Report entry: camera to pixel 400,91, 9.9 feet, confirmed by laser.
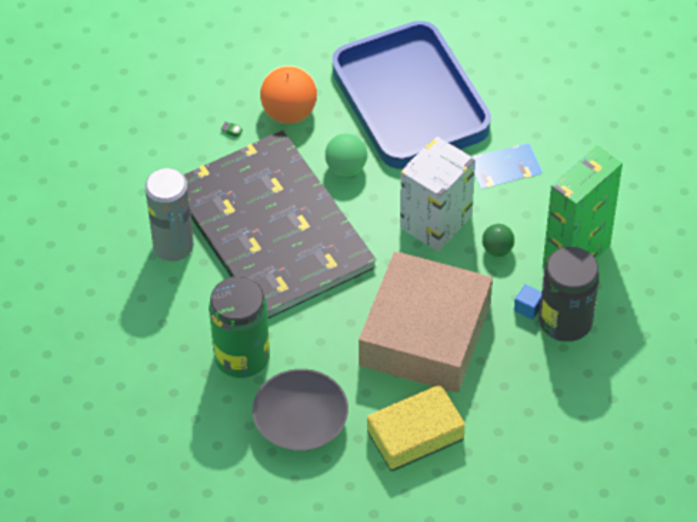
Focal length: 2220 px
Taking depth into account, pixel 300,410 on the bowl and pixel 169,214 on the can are 1 foot apart.
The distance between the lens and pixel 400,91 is 9.9 feet.
